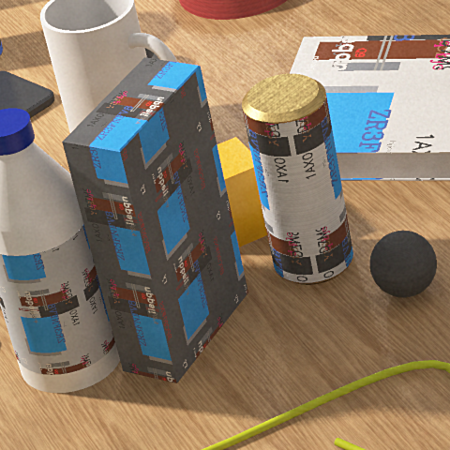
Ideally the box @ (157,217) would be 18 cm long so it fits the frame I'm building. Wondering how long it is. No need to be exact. Probably 19 cm.
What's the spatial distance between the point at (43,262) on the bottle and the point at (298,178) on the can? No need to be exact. My estimate is 17 cm.
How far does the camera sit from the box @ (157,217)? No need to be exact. Depth: 119 cm.
